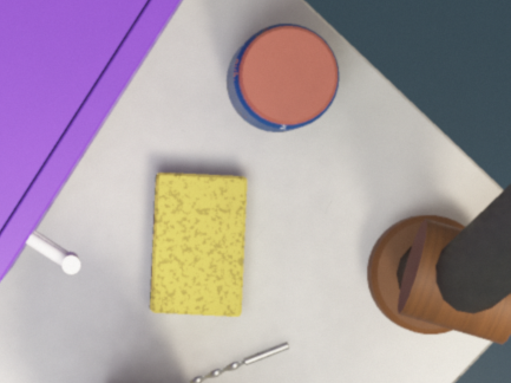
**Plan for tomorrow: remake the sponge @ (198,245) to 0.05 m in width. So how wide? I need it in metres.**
0.06 m.

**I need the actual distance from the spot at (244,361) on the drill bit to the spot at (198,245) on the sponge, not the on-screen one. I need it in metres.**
0.09 m.

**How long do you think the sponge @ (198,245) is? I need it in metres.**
0.1 m.

